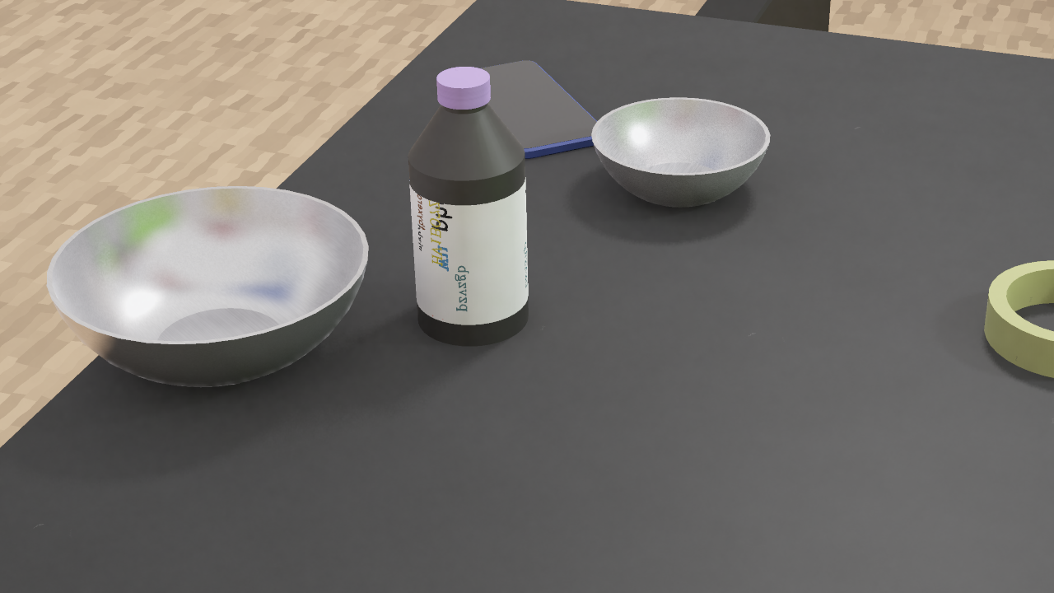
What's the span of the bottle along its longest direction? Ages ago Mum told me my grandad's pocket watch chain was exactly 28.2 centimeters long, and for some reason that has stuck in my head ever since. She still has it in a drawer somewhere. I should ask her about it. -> 16.5 centimeters or so.
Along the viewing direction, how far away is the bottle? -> It's about 103 centimeters away.
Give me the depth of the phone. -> Maybe 133.7 centimeters.
